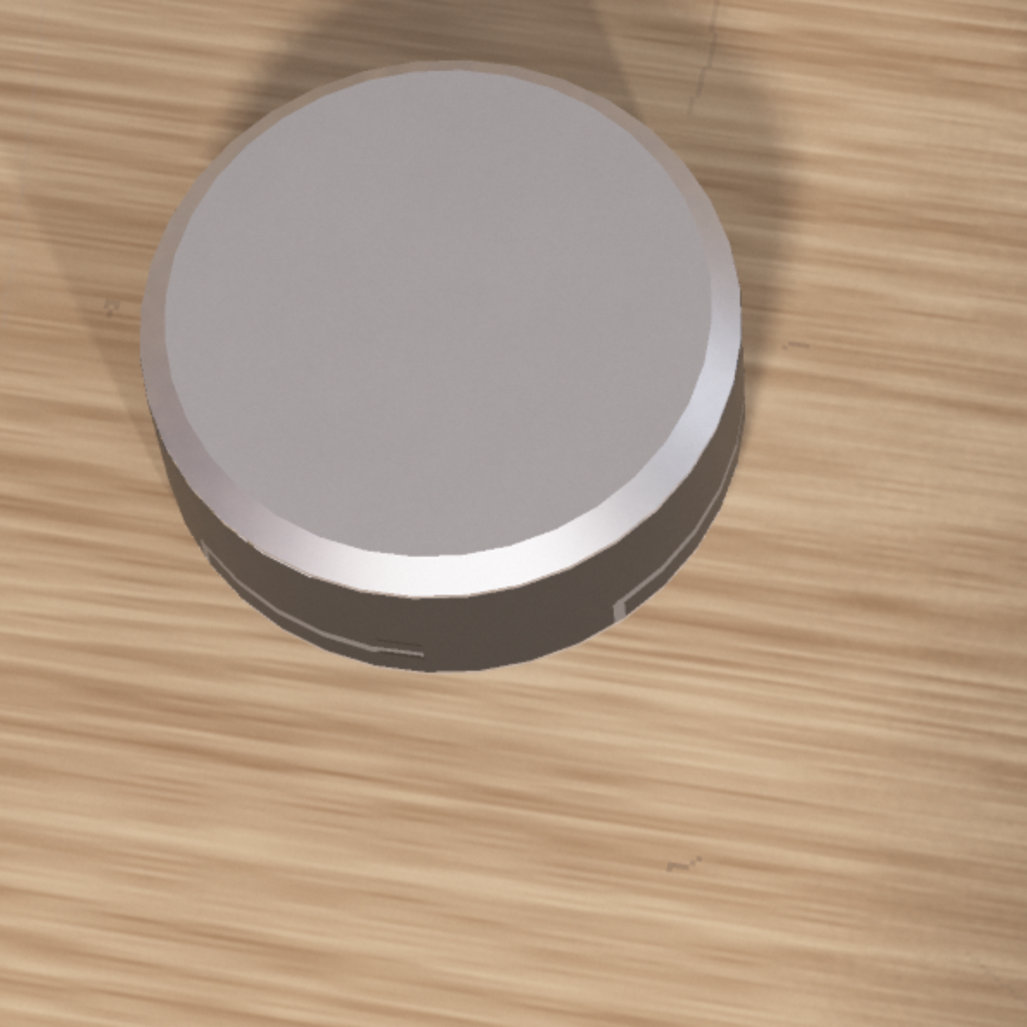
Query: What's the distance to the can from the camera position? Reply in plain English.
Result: The can is at a depth of 73.1 centimetres.
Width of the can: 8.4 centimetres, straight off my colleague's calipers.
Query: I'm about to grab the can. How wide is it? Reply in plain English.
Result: Width-wise, the can comes in at 8.4 centimetres.
